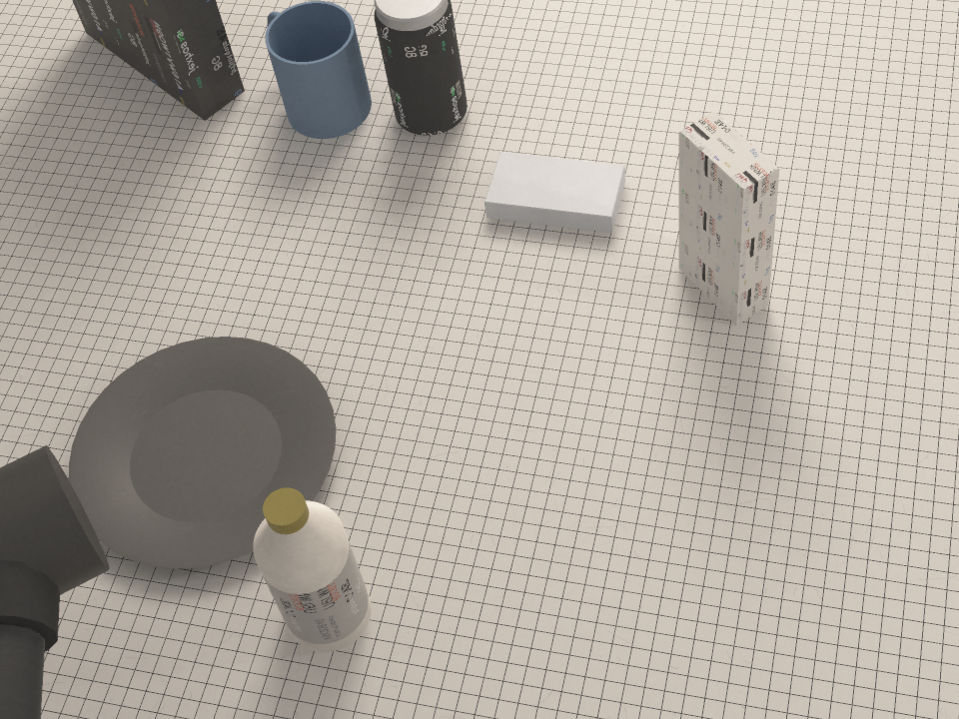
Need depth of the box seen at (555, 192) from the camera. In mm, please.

~1399 millimetres

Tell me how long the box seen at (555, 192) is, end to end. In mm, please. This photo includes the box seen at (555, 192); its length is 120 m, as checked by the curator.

That 120 m doesn't fit this picture. I'd estimate 120 millimetres.

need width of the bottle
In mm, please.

~64 millimetres

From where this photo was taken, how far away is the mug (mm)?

~1440 millimetres

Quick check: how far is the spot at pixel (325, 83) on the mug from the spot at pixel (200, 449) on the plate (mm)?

~373 millimetres

